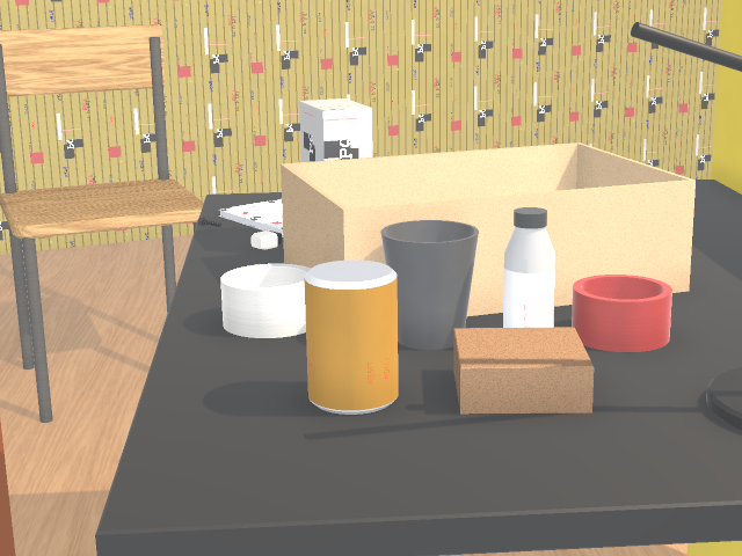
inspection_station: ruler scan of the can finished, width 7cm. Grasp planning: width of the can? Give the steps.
True size = 7.0 cm (as stated)
No estimate is needed, so the answer is 7.0 cm.
